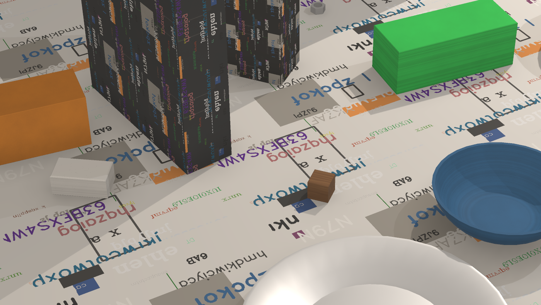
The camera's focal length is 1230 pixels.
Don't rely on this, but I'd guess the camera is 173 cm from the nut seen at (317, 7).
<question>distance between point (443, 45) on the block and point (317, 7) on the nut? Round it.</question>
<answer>20 cm</answer>
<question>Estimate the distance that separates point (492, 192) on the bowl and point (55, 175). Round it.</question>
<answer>43 cm</answer>
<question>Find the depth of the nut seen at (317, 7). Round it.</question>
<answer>149 cm</answer>
